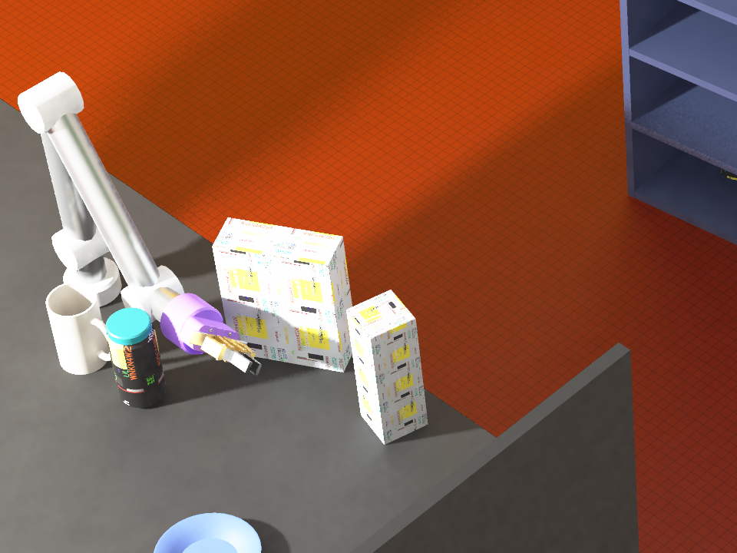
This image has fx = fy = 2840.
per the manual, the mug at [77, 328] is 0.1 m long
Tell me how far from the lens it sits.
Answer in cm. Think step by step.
Real size ≈ 10.0 cm (from the question)
Edges: (68, 282), (89, 373)
Apparent size = √((89 - 68)² + (373 - 282)²) = 93 px
Depth = focal length × real size / apparent size = 2840 × 10.0 / 93 = 305.4 cm
